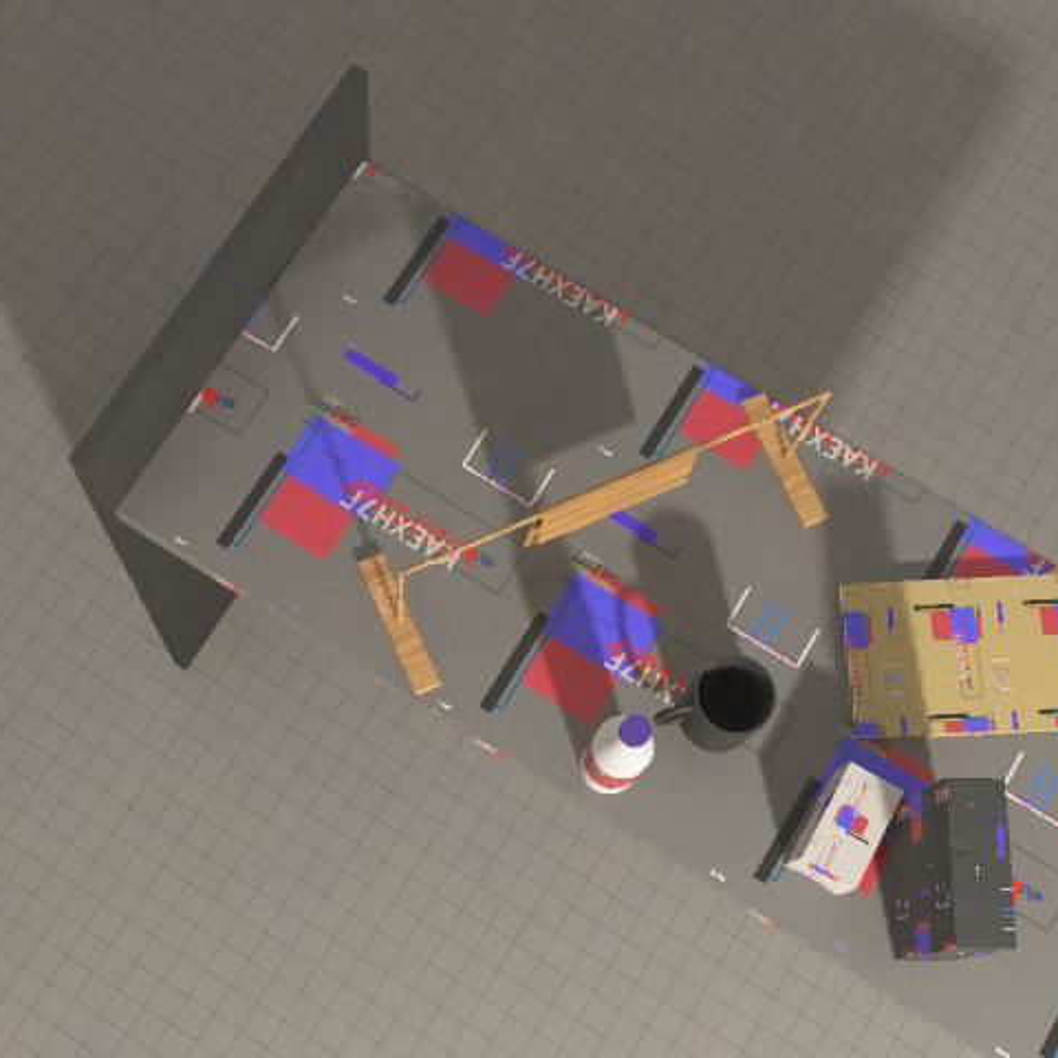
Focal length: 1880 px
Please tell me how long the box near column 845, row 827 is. 12 centimetres
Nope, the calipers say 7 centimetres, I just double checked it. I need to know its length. 7 centimetres
